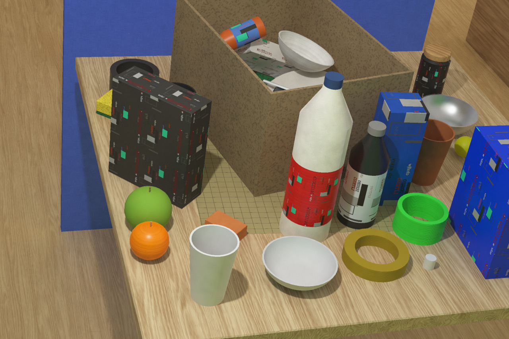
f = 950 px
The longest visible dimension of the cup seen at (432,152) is 13 cm.
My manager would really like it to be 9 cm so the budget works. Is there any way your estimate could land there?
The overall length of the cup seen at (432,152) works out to 13 cm.
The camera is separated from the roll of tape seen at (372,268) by 157 cm.
